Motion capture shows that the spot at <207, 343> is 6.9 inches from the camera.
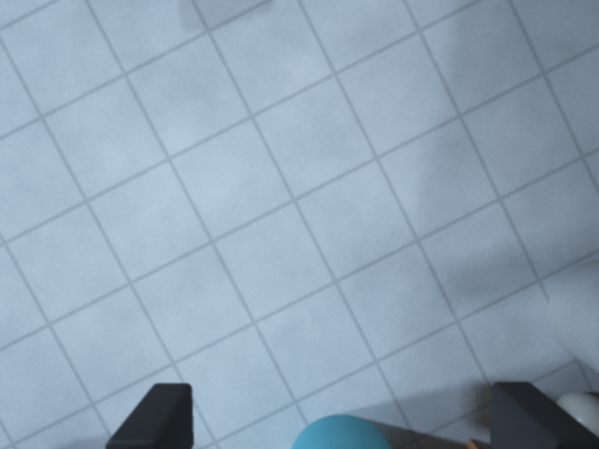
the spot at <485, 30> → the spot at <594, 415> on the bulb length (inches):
7.4
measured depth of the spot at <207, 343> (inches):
6.9
